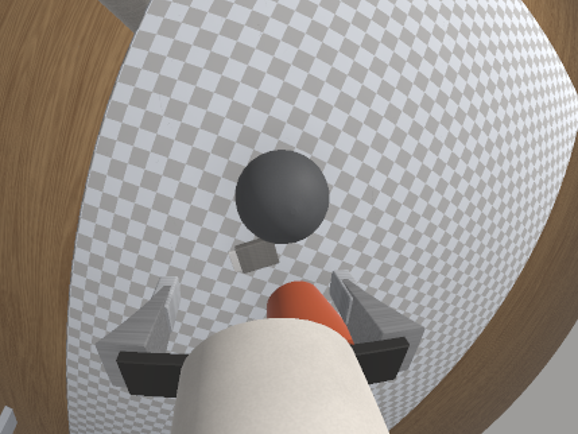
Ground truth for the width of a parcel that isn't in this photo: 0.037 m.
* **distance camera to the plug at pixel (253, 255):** 0.244 m.
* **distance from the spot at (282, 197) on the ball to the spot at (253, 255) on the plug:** 0.087 m.
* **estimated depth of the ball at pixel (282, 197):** 0.173 m.
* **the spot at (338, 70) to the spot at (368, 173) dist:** 0.091 m.
